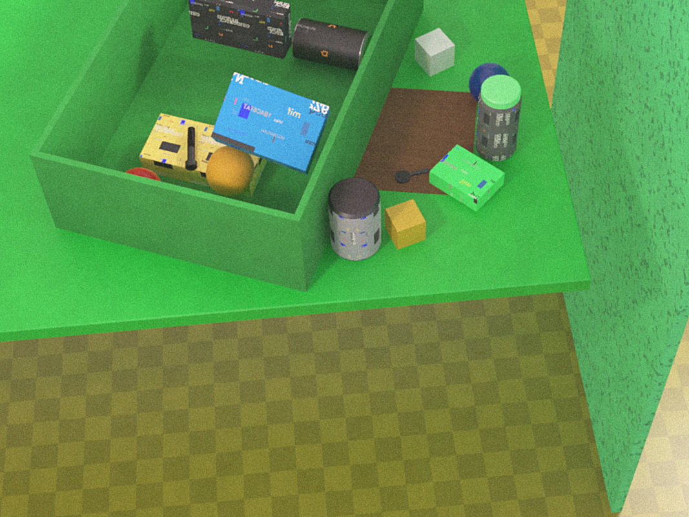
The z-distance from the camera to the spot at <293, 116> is 1.8 metres.
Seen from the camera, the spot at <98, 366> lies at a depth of 2.73 metres.
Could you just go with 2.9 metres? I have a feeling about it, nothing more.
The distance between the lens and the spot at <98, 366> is 2.73 metres.
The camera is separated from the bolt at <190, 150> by 1.92 metres.
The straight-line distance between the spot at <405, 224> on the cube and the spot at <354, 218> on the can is 0.1 metres.
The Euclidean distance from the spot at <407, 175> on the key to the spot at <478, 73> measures 0.2 metres.
